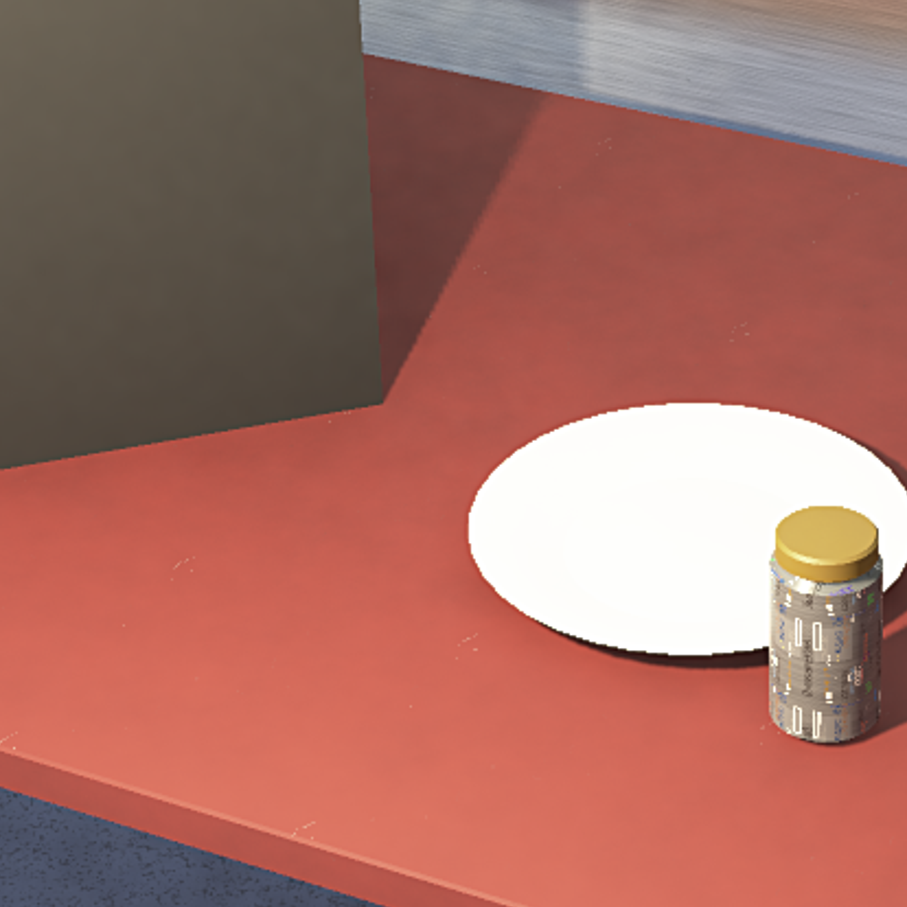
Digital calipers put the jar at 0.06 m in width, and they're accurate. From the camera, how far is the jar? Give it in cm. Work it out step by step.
Real span = 6.0 cm (your figure)
Edges: (770, 624), (881, 624)
Apparent span = 881 - 770 = 111 px
Focal length ~ 3950 px
Depth = focal length * real span / apparent span = 3950 * 6.0 / 111 = 213.5 cm
